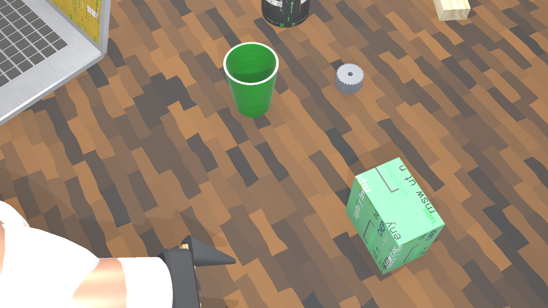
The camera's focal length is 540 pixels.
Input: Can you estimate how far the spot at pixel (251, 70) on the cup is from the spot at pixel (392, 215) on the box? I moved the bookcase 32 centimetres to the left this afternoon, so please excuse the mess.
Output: About 28.5 centimetres.
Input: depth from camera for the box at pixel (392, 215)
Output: About 55.6 centimetres.
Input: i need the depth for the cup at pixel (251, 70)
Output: About 72.1 centimetres.
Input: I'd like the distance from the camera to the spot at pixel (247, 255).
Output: About 63 centimetres.
